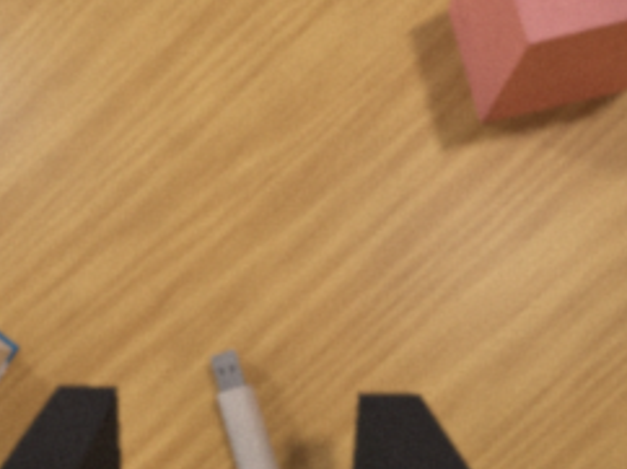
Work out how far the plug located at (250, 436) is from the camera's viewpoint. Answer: ~0.153 meters
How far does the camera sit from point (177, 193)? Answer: ~0.187 meters
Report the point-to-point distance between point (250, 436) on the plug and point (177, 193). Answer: ~0.089 meters
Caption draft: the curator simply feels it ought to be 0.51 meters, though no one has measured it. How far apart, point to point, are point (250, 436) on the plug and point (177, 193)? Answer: ~0.089 meters
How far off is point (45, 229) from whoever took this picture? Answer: ~0.184 meters
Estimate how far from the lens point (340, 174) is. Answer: ~0.187 meters
